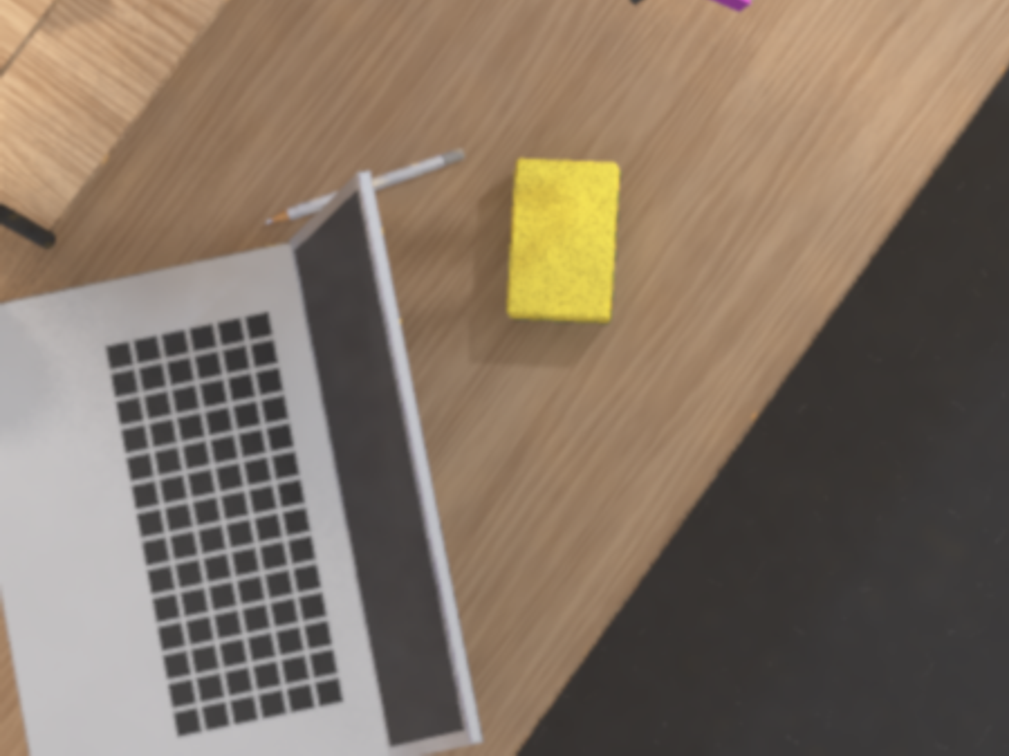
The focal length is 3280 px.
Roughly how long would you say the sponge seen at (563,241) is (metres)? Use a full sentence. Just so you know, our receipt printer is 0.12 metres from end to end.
The longest visible dimension of the sponge seen at (563,241) is 0.1 metres.
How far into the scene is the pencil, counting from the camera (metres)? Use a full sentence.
The camera sees the pencil at a depth of 2.21 metres.
